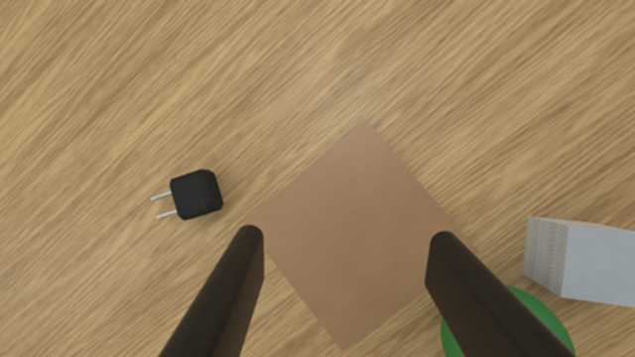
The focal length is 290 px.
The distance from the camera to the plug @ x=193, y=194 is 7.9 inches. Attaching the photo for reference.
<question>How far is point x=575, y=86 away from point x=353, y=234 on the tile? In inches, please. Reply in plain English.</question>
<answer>The distance from point x=353, y=234 on the tile to point x=575, y=86 is 6.7 inches.</answer>
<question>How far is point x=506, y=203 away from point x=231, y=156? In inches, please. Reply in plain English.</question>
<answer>The 3D distance between point x=506, y=203 and point x=231, y=156 comes to 7.6 inches.</answer>
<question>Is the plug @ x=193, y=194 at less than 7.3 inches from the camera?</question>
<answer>no</answer>
